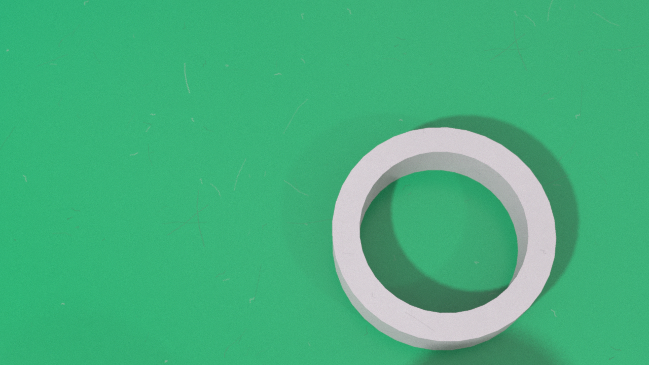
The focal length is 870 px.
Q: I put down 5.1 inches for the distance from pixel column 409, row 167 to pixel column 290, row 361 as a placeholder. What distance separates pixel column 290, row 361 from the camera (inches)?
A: Close to 15.6 inches.
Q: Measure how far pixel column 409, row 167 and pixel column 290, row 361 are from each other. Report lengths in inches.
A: Around 4.2 inches.
